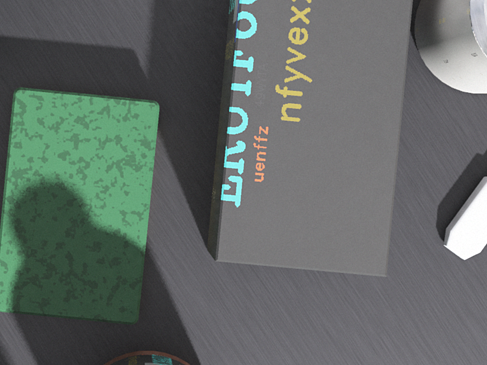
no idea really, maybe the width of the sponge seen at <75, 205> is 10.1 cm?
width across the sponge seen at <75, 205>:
5.8 cm
